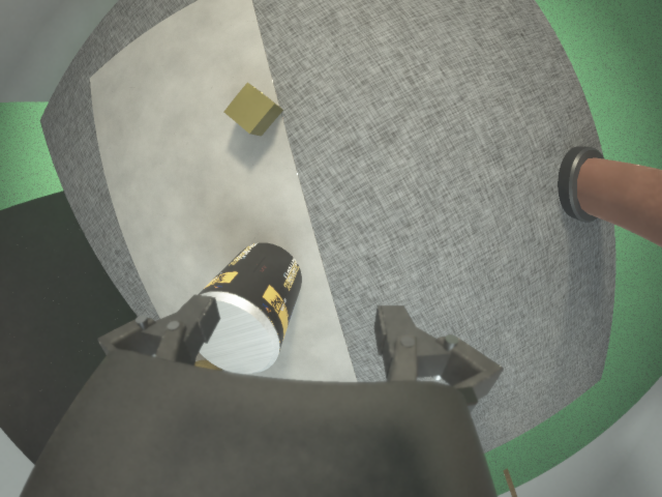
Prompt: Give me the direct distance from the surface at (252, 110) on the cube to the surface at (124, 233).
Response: 23 cm

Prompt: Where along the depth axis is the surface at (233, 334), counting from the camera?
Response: 17 cm

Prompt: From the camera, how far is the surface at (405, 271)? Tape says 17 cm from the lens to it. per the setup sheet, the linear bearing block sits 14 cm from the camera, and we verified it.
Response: 17 cm

